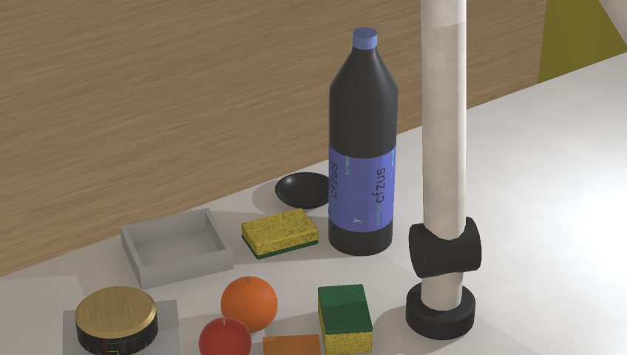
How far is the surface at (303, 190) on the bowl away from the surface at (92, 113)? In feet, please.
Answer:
6.6 ft.
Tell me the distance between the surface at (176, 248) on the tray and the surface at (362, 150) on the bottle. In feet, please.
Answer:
1 ft.
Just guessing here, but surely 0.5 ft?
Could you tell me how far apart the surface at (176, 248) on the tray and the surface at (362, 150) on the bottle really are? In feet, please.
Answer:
1 ft.
